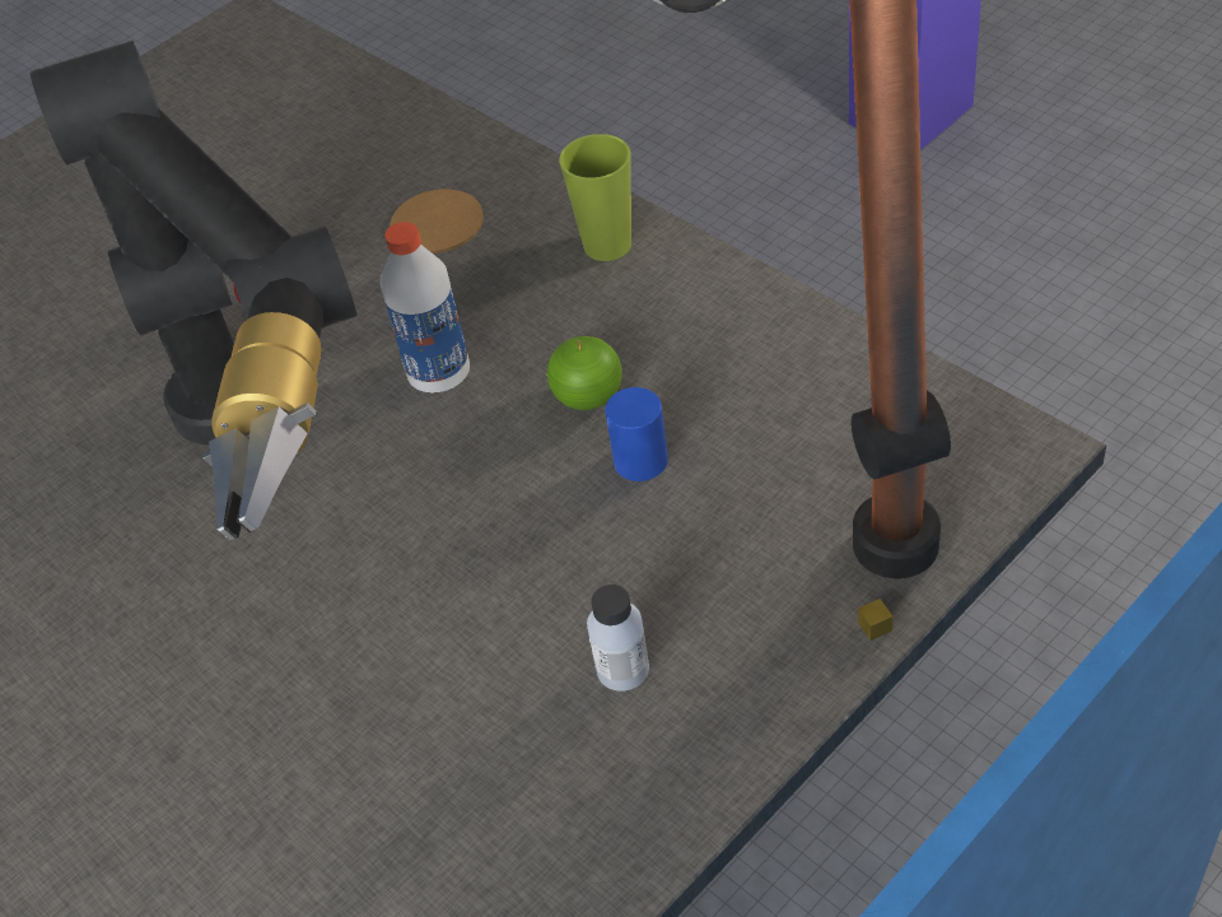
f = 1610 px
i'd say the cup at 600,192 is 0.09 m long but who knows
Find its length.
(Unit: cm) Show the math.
Depth ≈ 161.9 cm
Edges: (595, 134), (595, 259)
Span in the image = 259 − 134 = 125 px
Actual span = depth × span in the image / focal length = 161.9 × 125 / 1610 = 12.6 cm
